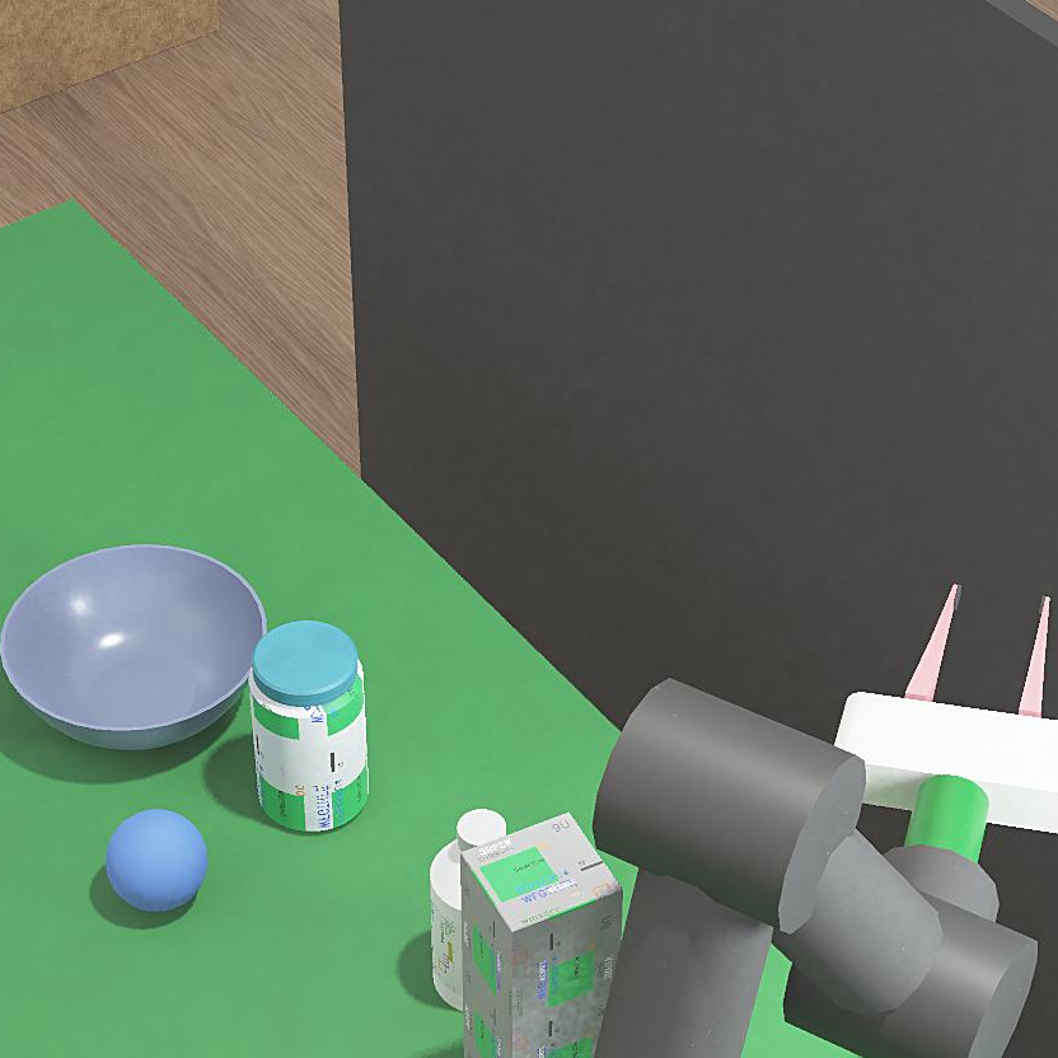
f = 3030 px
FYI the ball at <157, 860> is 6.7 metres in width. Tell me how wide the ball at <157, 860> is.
6.7 metres can't be right. It looks like about 0.06 metres.
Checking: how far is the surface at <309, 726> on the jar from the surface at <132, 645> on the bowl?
approx. 0.25 metres
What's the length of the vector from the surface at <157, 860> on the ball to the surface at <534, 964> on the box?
approx. 0.32 metres
